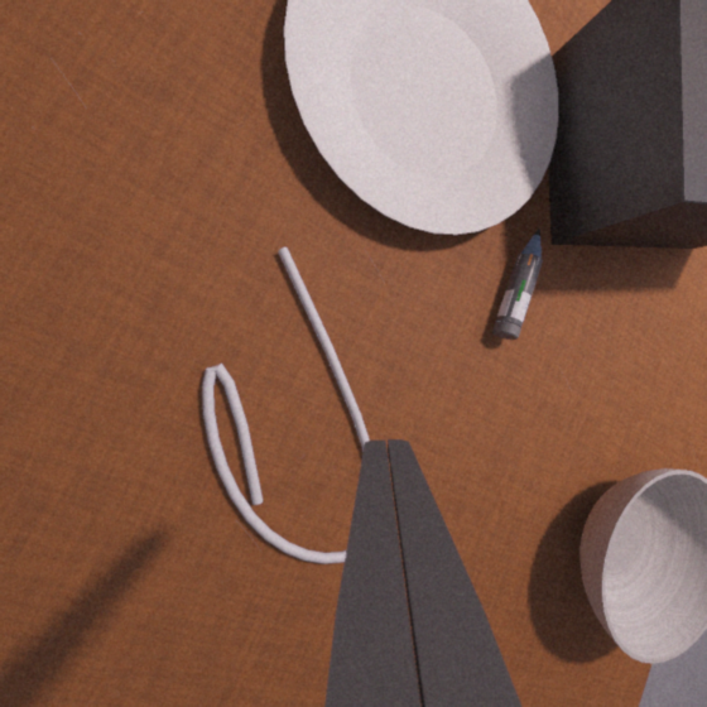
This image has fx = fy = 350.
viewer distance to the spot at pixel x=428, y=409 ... 253 mm
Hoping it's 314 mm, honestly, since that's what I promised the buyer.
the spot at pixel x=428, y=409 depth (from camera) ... 253 mm
